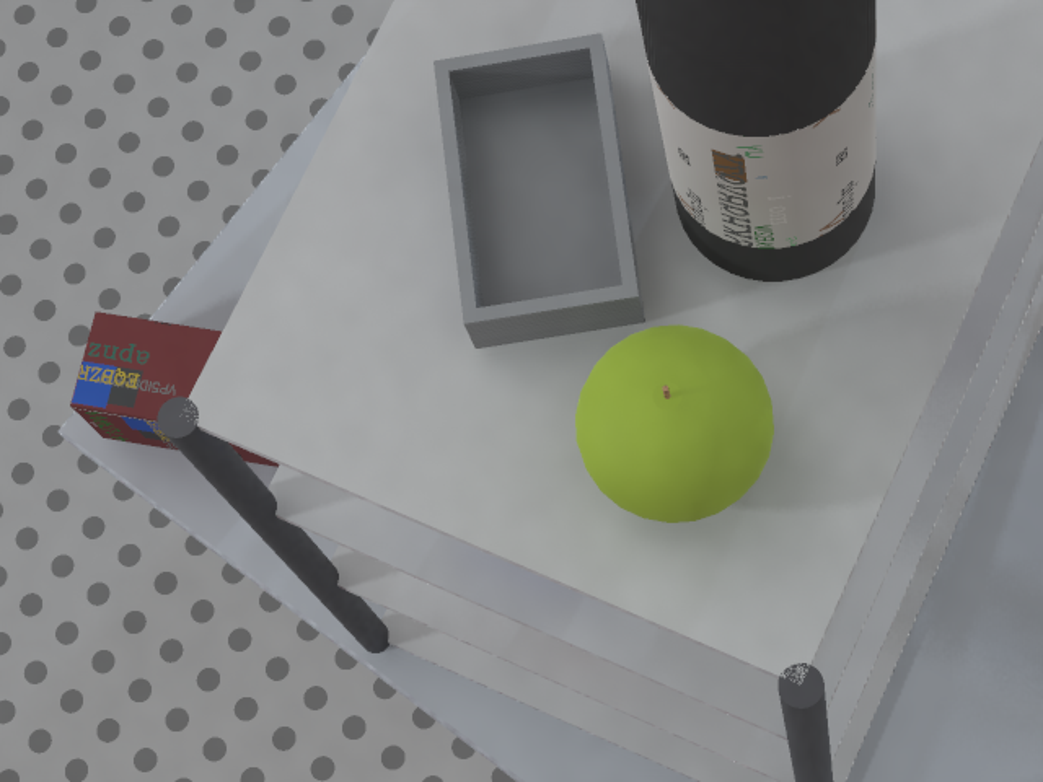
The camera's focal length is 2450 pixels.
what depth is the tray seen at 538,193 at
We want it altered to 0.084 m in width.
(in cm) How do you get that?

Actual size ≈ 7.6 cm
Edges: (450, 203), (624, 179)
Apparent size = √((624 - 450)² + (203 - 179)²) = 176 px
Distance from the camera = focal length × actual size / apparent size = 2450 × 7.6 / 176 = 105.8 cm
